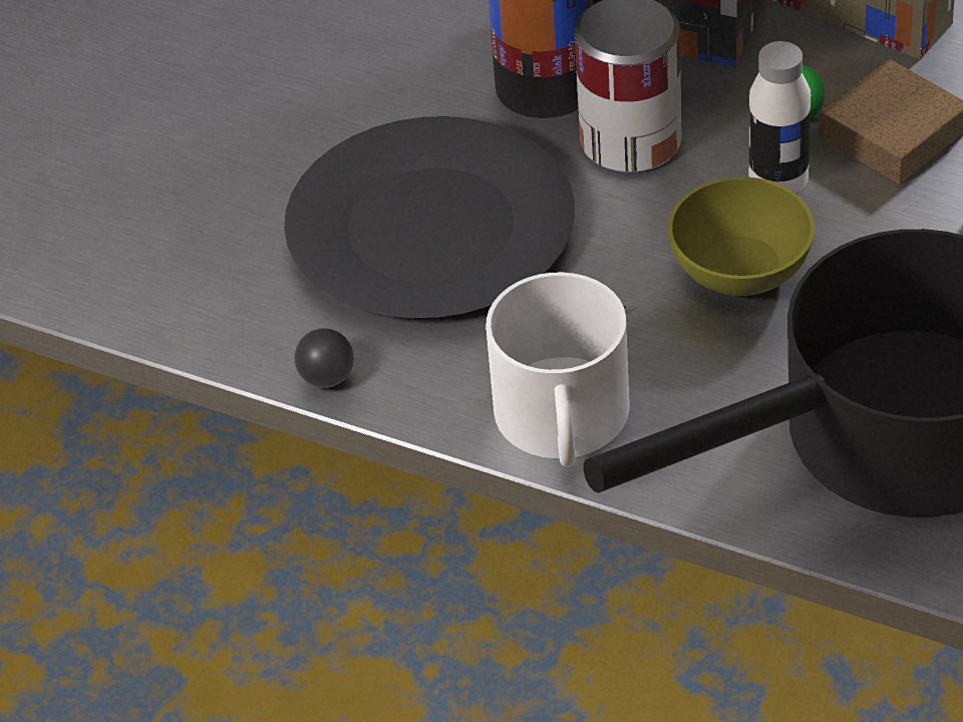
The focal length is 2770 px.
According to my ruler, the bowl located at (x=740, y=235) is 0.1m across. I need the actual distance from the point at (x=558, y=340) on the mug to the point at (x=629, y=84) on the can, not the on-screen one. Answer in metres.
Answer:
I get 0.2m.
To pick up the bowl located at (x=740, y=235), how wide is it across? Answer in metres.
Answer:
No need to estimate: it's 0.1m.
